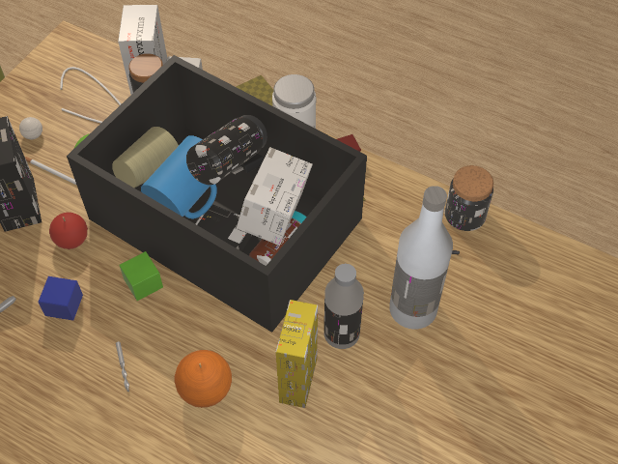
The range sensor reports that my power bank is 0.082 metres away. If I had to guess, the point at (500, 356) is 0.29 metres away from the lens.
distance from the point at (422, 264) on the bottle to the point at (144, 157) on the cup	0.49 metres
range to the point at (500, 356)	1.37 metres
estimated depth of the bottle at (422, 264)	1.24 metres
